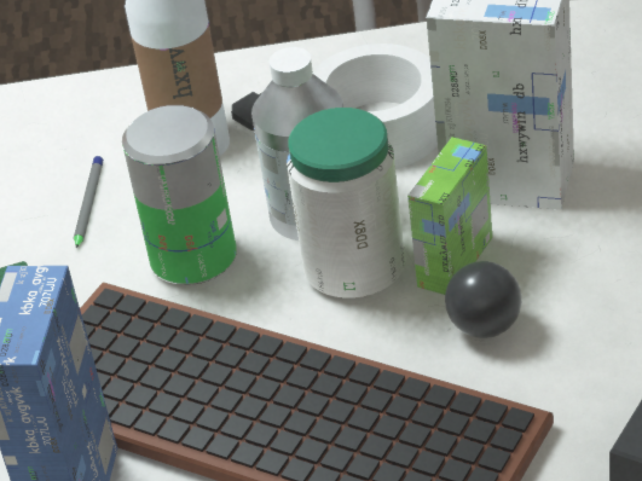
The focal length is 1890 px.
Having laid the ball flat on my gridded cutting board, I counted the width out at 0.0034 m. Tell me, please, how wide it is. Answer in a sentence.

Roughly 0.05 m. The 0.0034 m figure must have the wrong number or unit.

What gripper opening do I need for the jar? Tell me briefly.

0.07 m

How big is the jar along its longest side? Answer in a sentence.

My estimate is 0.14 m.

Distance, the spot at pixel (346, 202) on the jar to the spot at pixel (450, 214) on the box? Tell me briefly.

Roughly 0.07 m in a straight line.

